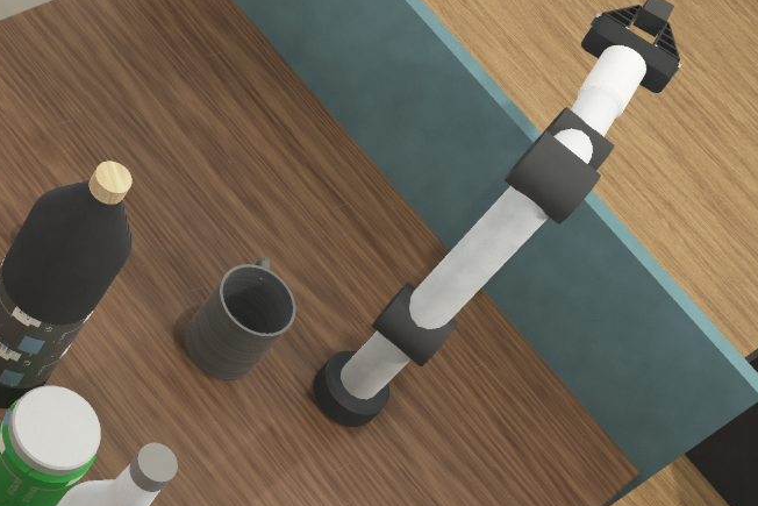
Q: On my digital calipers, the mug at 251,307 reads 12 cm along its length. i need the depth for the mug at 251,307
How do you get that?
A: Actual size: about 12.0 cm (given)
Endpoints: (199, 368), (278, 276)
Apparent size = sqrt((278 - 199)^2 + (368 - 276)^2) = 121 px
Focal length: about 1580 px
Depth = focal length * actual size / apparent size = 1580 * 12.0 / 121 = 156.7 cm
